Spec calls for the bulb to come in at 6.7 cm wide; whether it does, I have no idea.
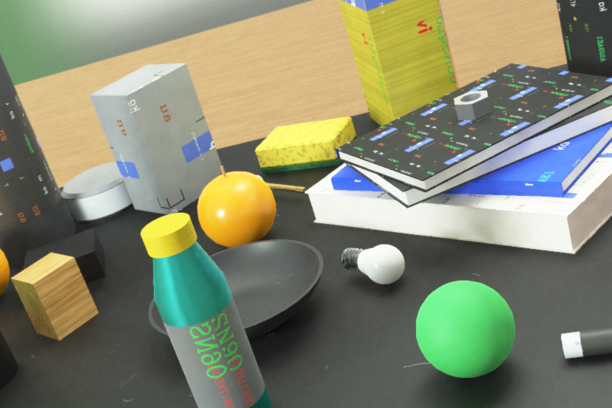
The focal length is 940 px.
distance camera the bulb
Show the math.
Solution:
Physical size ≈ 2.4 cm
Edges: (373, 247), (373, 280)
Size in pixels = 280 − 247 = 33 px
Distance = focal length × physical size / size in pixels = 940 × 2.4 / 33 = 68.4 cm
